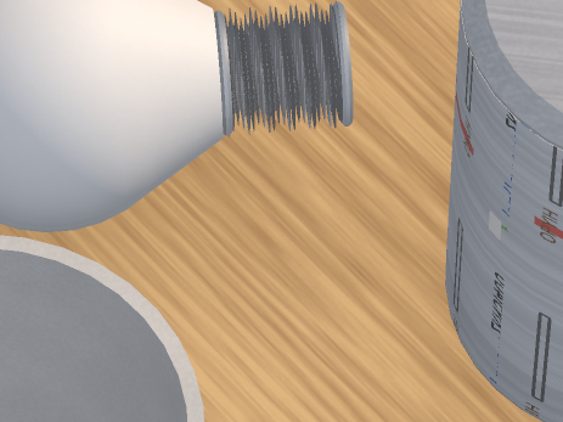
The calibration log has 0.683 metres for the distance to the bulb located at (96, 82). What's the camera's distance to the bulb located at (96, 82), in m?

The depth is 0.683 metres.

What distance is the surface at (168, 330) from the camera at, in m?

That's 0.637 metres.

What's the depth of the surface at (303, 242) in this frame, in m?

0.714 metres from the camera.

